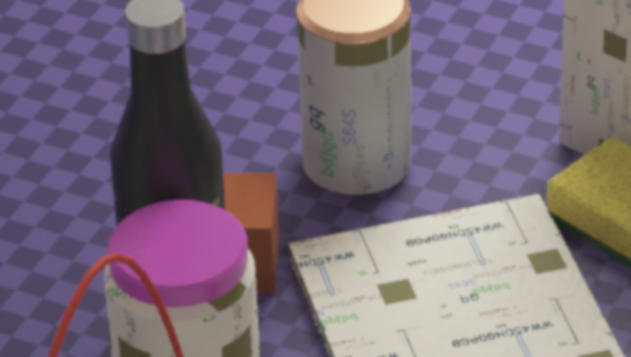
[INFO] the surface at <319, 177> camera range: 5.6 feet.
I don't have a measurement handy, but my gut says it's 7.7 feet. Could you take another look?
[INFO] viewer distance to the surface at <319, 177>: 5.6 feet.
